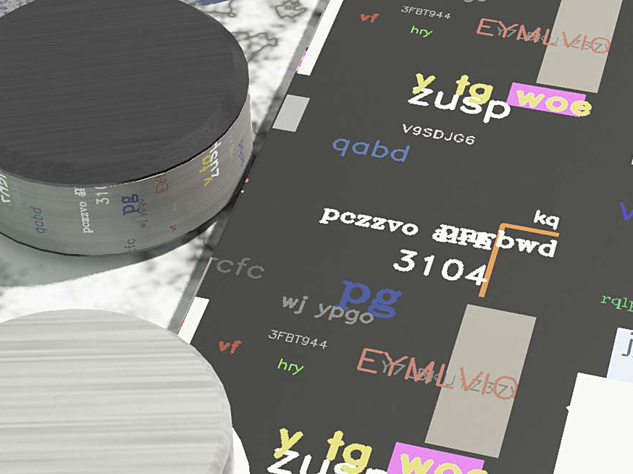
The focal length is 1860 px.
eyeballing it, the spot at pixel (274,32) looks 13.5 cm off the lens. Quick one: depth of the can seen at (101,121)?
Approx. 50.1 cm.
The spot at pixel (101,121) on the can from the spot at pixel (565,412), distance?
Approx. 14.9 cm.
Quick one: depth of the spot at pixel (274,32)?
Approx. 58.4 cm.
